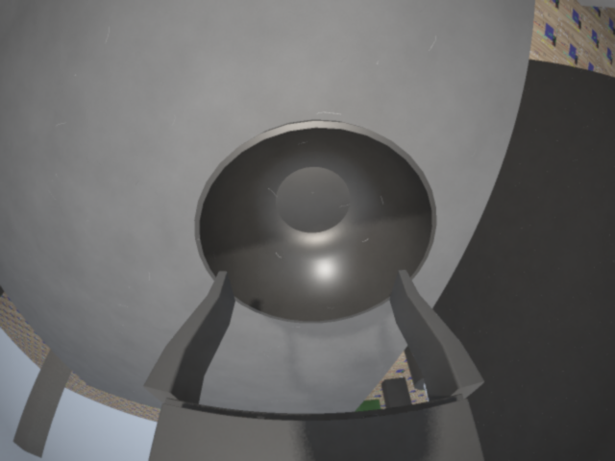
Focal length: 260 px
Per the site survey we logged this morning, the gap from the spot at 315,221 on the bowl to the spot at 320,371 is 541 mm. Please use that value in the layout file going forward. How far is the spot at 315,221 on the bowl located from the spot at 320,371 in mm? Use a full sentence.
From the spot at 315,221 on the bowl to the spot at 320,371 it is 541 mm.
